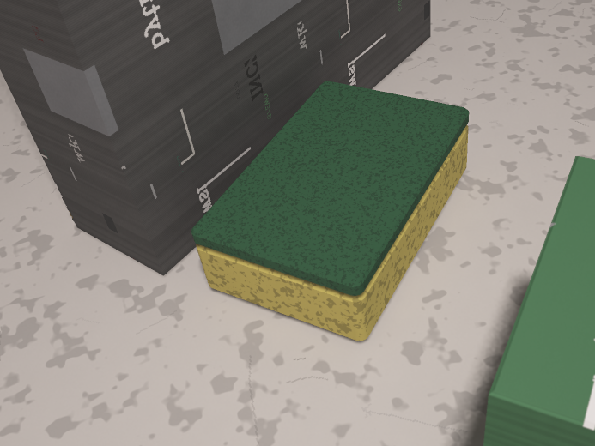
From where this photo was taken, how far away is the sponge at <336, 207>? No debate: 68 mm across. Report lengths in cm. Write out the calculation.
True size ~ 6.8 cm, as given
Opposite edges: (260, 152), (421, 246)
Size in pixels = sqrt((421 - 260)**2 + (246 - 152)**2) = 186 px
Focal length ~ 700 px
Distance = focal length * true size / size in pixels = 700 * 6.8 / 186 = 25.6 cm
